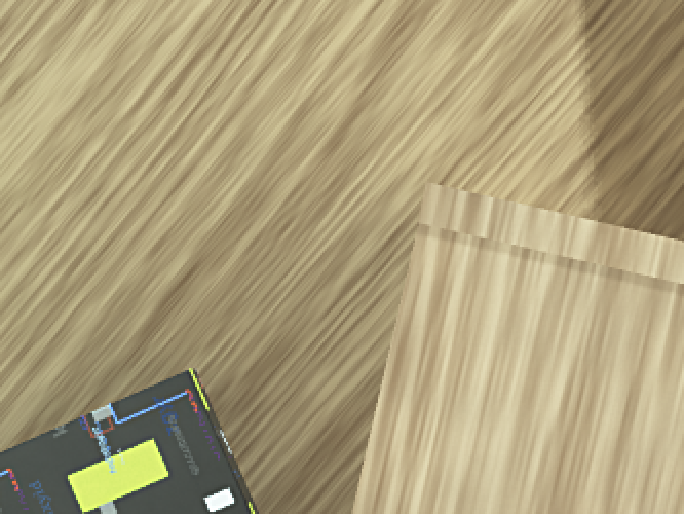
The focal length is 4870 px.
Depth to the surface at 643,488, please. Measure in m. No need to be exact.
about 1.5m
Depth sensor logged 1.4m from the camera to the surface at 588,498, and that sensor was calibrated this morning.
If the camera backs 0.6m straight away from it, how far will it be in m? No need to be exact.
2m
